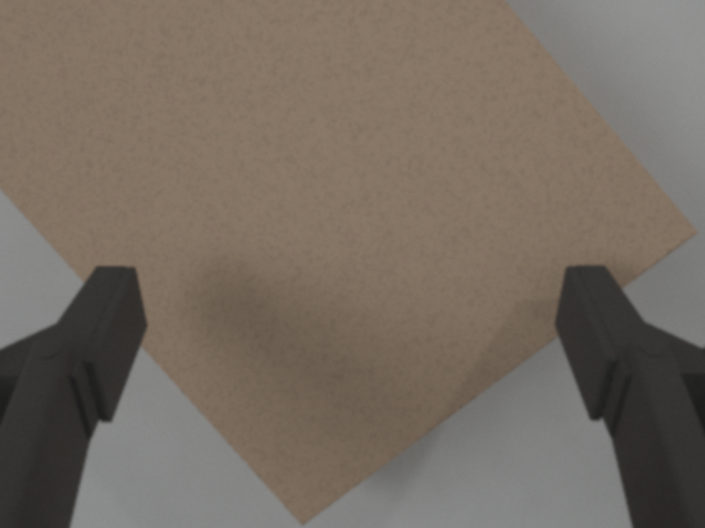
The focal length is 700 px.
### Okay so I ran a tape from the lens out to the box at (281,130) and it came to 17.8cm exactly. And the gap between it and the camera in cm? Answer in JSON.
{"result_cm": 17.8}

